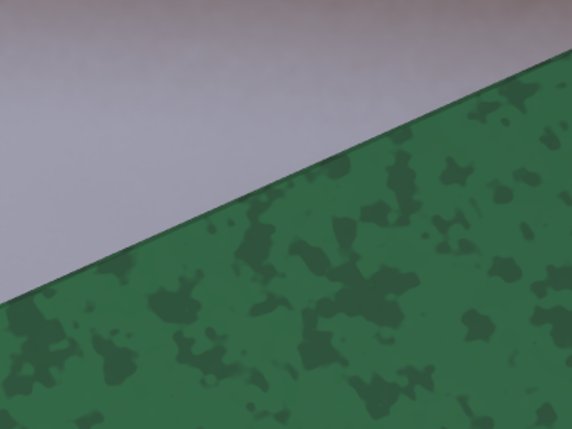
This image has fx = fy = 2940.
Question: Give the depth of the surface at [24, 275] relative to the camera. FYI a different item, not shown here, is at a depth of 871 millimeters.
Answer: Somewhere near 347 millimeters.

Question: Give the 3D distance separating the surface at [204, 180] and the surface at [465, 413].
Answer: About 65 millimeters, straight-line.

